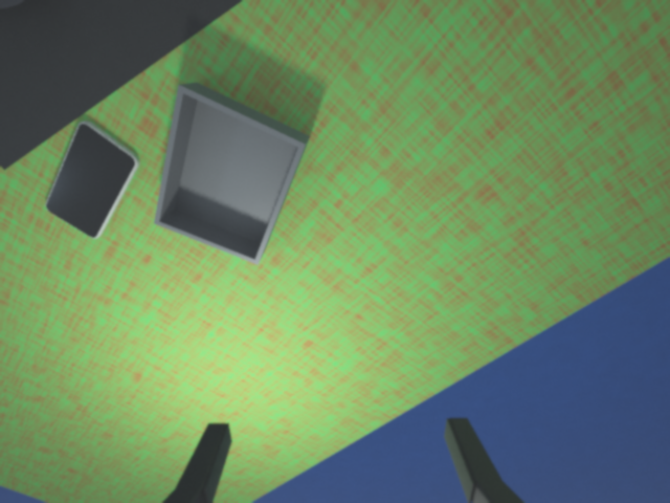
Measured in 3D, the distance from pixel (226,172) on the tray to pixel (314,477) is 86.4 inches.
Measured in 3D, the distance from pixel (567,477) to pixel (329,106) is 97.2 inches.
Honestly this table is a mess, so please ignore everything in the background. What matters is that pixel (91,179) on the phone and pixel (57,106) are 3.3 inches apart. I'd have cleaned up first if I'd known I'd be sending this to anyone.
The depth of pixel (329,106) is 13.9 inches.
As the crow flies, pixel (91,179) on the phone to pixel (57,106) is 3.3 inches.
